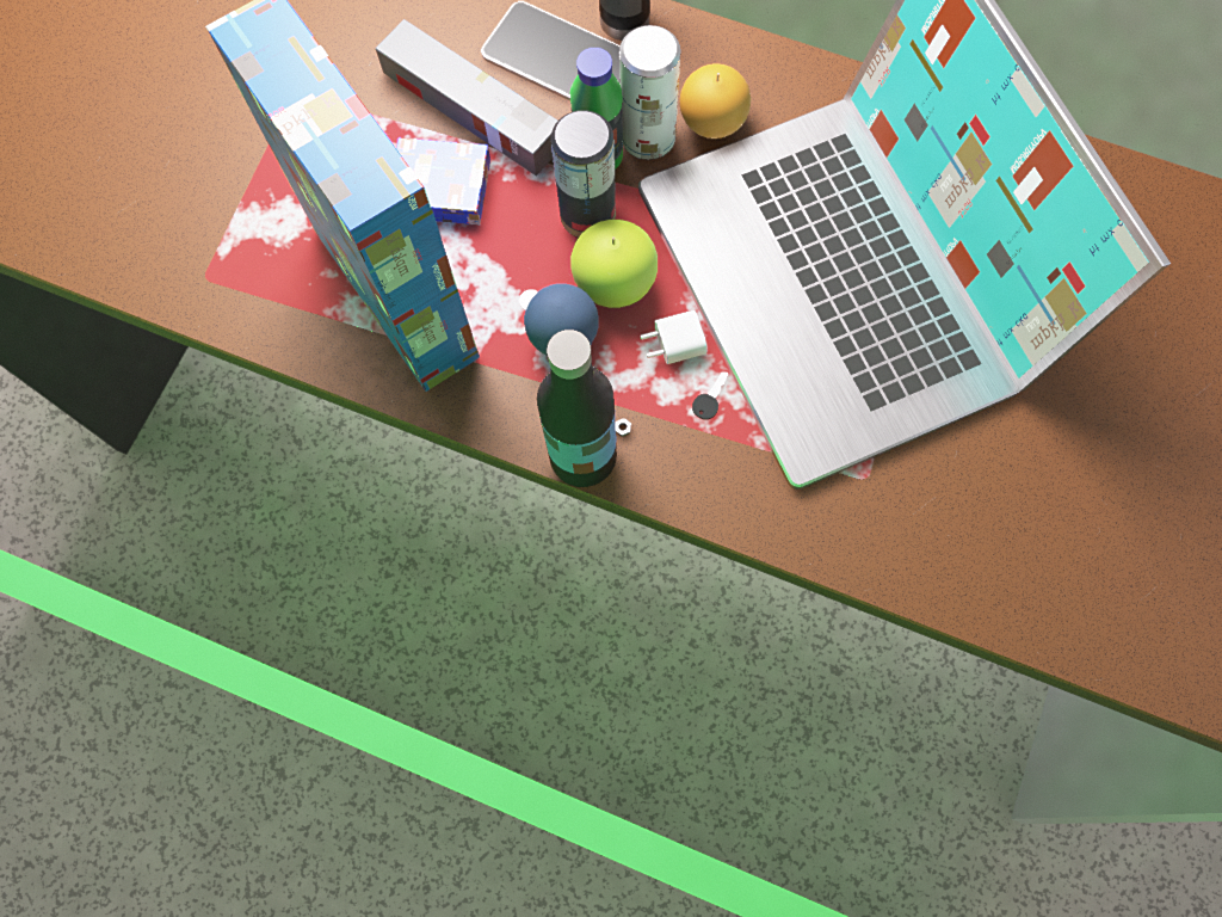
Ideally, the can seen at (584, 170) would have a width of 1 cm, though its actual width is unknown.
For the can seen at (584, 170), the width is 5 cm.
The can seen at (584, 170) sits 95 cm from the camera.
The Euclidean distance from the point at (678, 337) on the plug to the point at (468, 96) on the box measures 31 cm.
